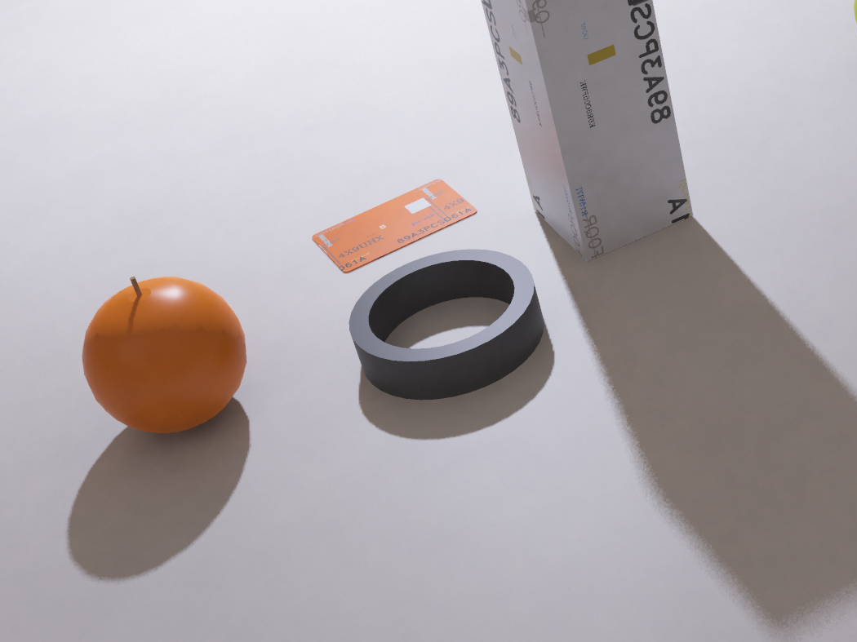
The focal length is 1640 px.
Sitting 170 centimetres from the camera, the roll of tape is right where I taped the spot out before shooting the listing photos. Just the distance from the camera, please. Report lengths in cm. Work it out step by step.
Distance from the camera ≈ 170.0 cm (as stated)
Answer: 170.0 cm
